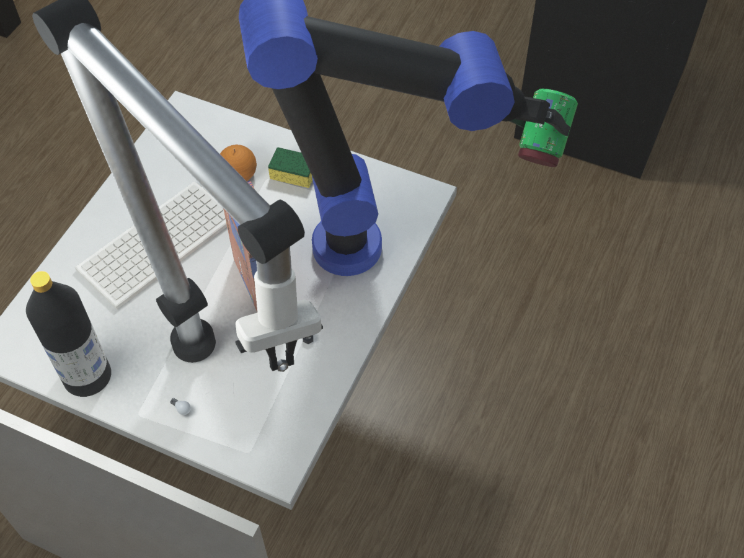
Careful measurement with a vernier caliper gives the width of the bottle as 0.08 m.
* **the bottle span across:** 0.08 m
